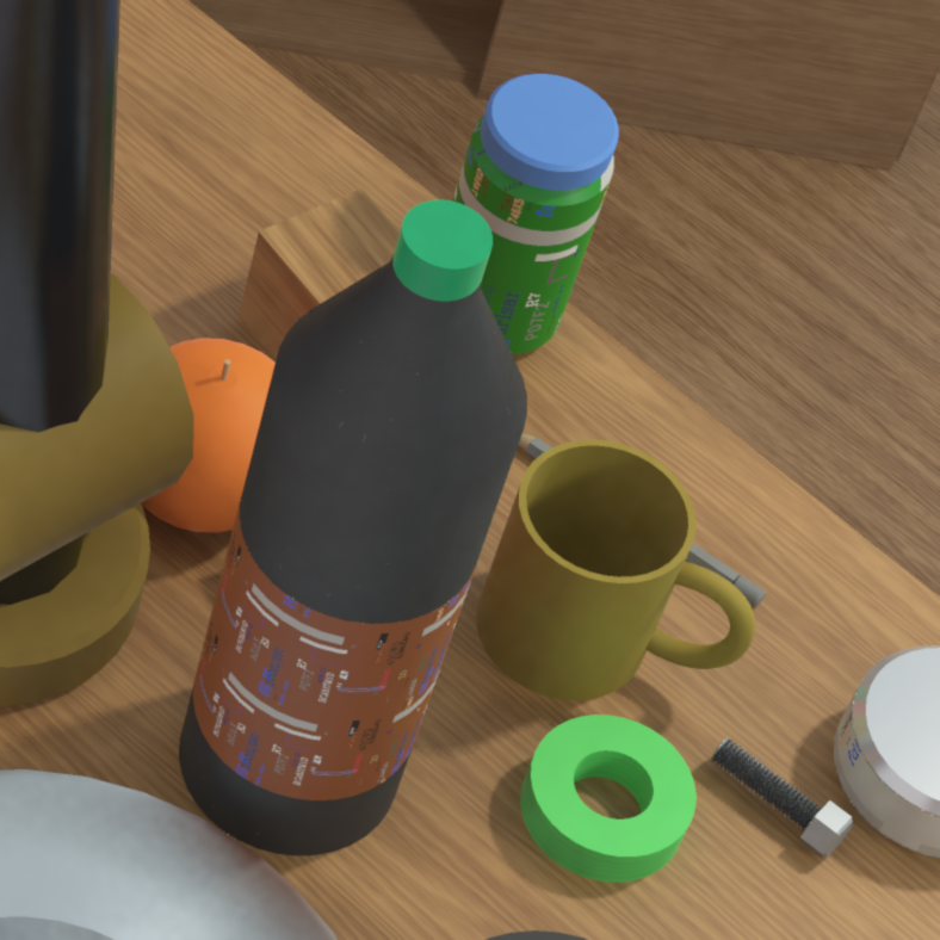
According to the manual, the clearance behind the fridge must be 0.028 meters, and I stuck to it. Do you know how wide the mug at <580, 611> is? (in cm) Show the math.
Distance ~ 137.2 cm
Endpoints: (481, 595), (691, 542)
Size in pixels = sqrt((691 - 481)**2 + (595 - 542)**2) = 217 px
Focal length ~ 3440 px
Actual size = distance * size in pixels / focal length = 137.2 * 217 / 3440 = 8.7 cm
